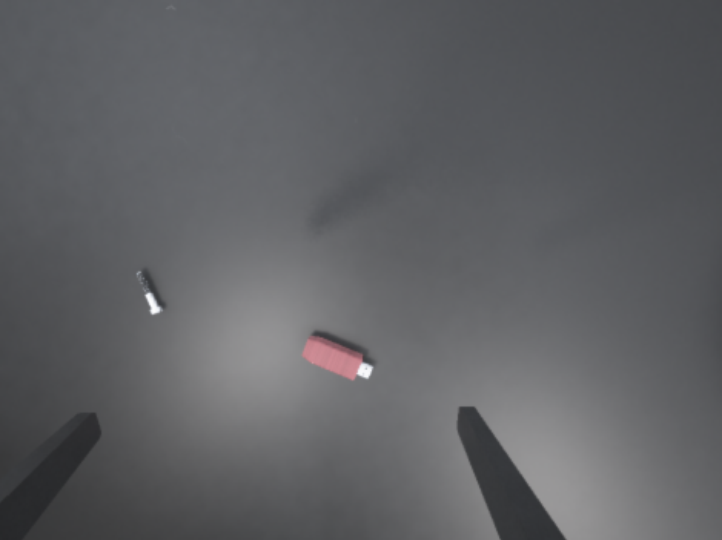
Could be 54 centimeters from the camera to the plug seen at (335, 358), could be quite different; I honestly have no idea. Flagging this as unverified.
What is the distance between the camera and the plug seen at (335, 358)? 19.9 centimeters
